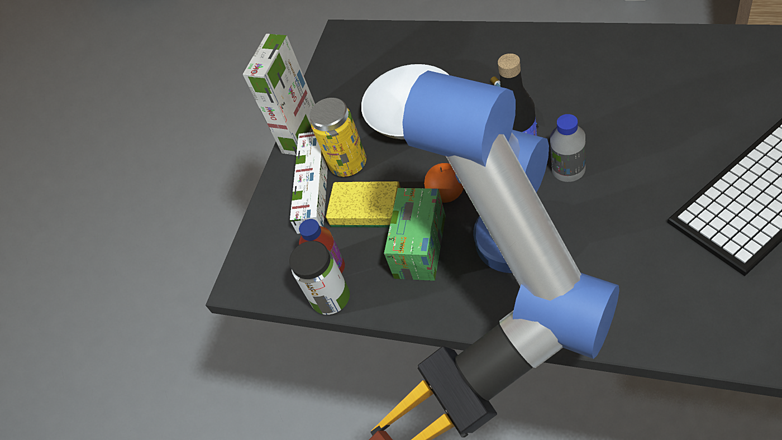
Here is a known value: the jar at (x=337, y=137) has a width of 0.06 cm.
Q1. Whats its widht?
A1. About 0.06 m, going by the photo. Is 0.06 cm a typo?

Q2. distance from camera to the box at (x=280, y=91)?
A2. 1.24 m

